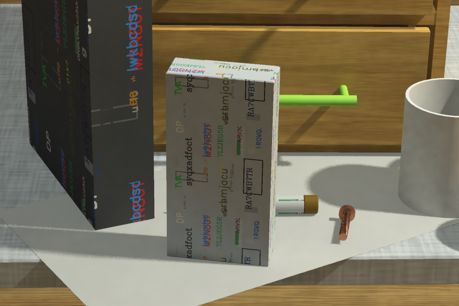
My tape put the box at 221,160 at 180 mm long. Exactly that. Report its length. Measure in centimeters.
18 cm

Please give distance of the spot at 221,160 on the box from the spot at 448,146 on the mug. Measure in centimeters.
about 22.8 cm

